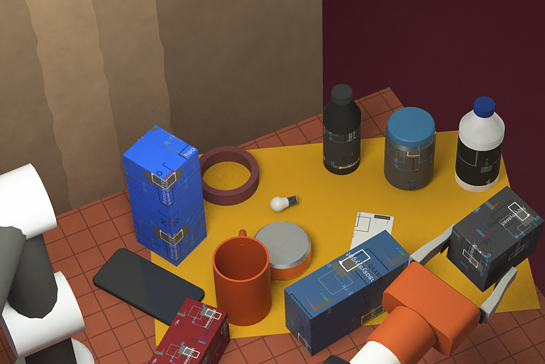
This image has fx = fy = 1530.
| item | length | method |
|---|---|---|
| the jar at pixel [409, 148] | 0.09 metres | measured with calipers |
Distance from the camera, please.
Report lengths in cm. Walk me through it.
Physical size ≈ 9.0 cm (as stated)
Endpoints: (406, 190), (412, 107)
Size in the image = √((412 - 406)² + (190 - 107)²) = 83 px
Distance from the camera = focal length × physical size / size in the image = 1530 × 9.0 / 83 = 165.9 cm
